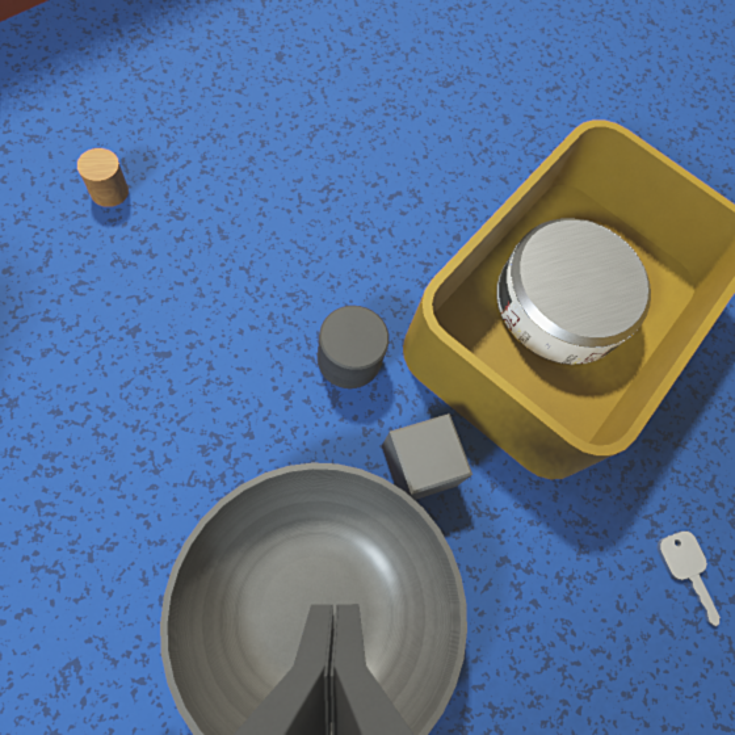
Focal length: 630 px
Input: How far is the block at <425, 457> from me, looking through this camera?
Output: In camera coordinates, the block at <425, 457> has a depth of 31.7 cm.
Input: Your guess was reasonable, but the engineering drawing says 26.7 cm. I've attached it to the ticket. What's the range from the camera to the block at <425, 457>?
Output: Seen from the camera, the block at <425, 457> lies at a depth of 26.7 cm.
